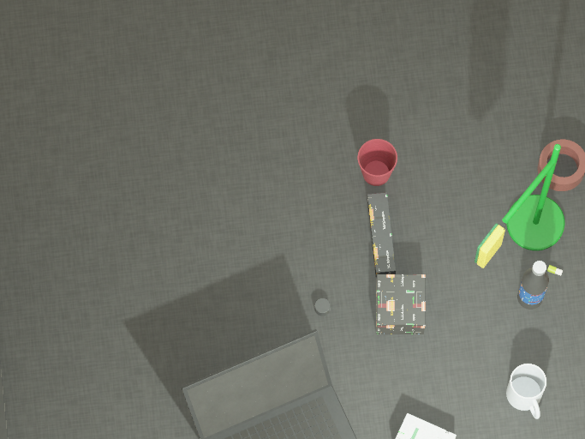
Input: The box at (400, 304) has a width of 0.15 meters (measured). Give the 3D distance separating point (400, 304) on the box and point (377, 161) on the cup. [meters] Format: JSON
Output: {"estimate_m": 0.53}
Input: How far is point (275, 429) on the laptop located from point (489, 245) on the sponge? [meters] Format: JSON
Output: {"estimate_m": 0.93}
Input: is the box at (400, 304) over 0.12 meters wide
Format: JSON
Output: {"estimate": true}
